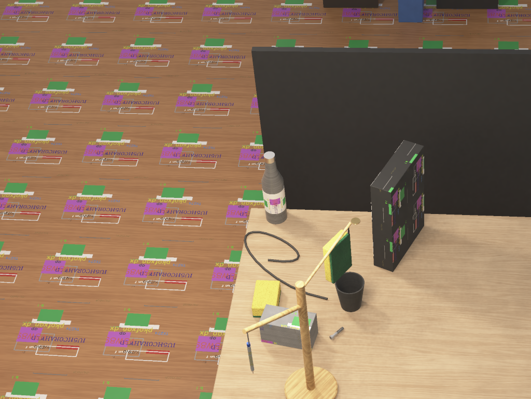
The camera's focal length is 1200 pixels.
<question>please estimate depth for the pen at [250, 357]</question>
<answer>2.61 m</answer>
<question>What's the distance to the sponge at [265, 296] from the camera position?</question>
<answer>3.09 m</answer>
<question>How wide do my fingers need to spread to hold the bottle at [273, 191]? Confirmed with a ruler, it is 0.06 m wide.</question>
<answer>0.06 m</answer>
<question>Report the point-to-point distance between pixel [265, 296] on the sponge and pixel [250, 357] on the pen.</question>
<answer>0.51 m</answer>
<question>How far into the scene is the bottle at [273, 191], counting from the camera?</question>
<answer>3.38 m</answer>
